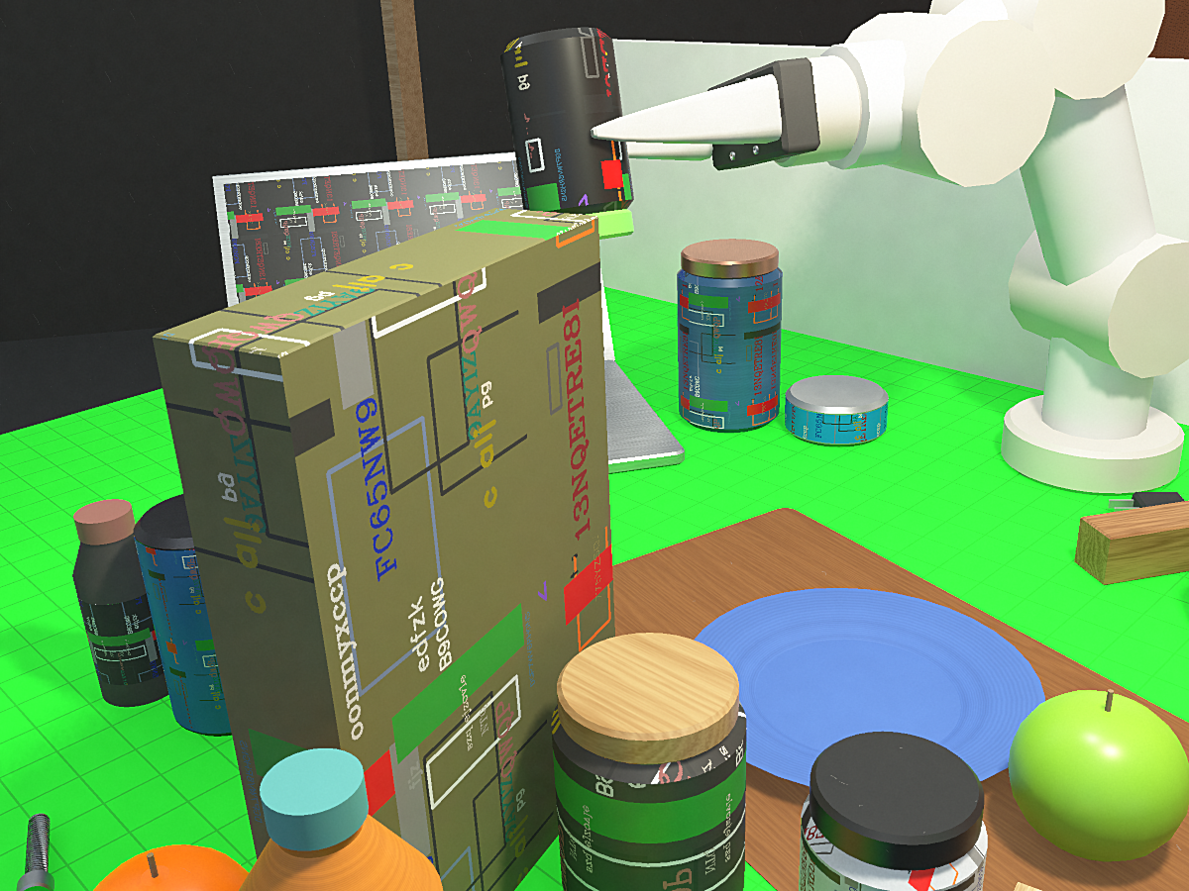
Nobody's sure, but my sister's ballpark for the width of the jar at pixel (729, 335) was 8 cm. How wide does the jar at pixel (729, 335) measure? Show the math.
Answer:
Distance from the camera ≈ 97.7 cm
Edge pixels: (678, 335), (780, 335)
Apparent span = 780 - 678 = 102 px
Focal length ≈ 1170 px
Physical span = distance from the camera × apparent span / focal length = 97.7 × 102 / 1170 = 8.5 cm
